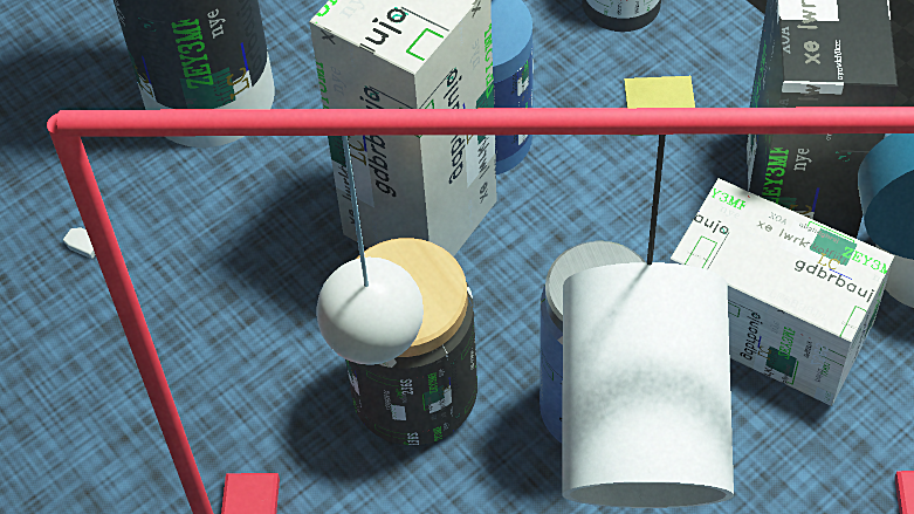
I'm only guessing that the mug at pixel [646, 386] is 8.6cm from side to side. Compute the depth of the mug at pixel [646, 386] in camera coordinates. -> roughly 63.7cm
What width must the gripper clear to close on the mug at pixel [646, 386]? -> roughly 6.4cm
